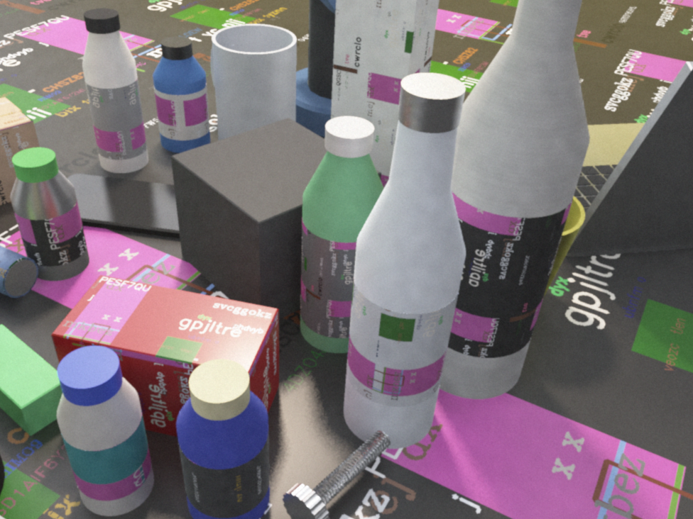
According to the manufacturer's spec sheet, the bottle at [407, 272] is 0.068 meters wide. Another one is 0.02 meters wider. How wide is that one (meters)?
Going by the figure you gave, it's 0.088 meters.
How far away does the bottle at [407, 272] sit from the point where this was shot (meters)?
Seen from the camera, the bottle at [407, 272] lies at a depth of 0.425 meters.
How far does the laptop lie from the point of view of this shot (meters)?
The distance between the lens and the laptop is 0.622 meters.
